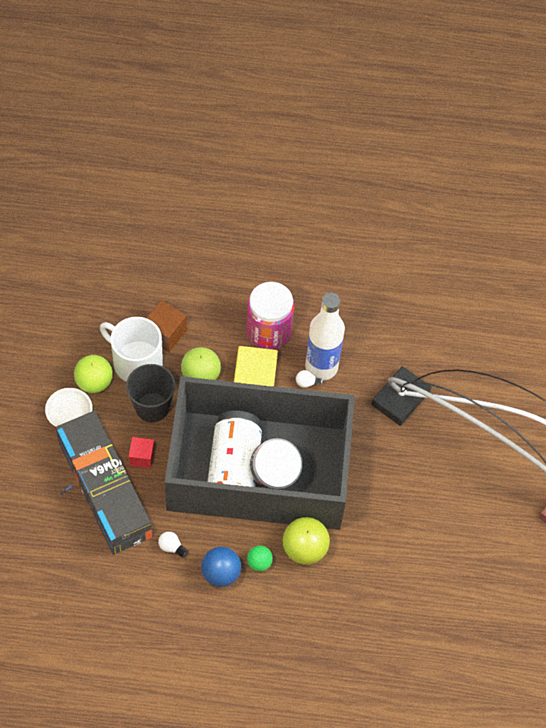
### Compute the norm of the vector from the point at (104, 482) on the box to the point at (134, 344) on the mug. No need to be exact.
0.3 m

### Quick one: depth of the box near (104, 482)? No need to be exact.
2.5 m

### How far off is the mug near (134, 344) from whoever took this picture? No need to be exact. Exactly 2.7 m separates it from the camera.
2.7 m

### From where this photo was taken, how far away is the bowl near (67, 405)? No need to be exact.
2.6 m

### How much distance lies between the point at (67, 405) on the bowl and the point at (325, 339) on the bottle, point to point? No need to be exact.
0.5 m

